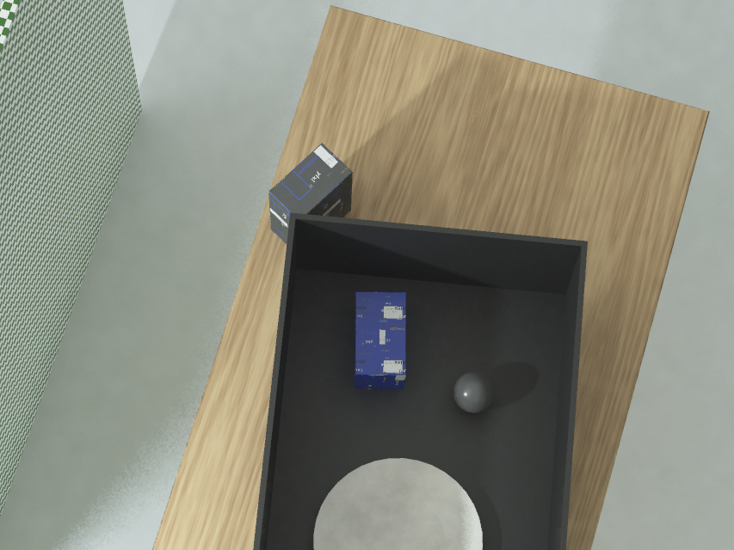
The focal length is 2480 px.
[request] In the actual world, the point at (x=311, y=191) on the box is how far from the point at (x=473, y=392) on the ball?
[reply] around 1.2ft
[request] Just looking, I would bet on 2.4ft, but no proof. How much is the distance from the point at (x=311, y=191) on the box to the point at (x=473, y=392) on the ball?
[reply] around 1.2ft
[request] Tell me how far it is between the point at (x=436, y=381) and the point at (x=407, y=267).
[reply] around 0.5ft
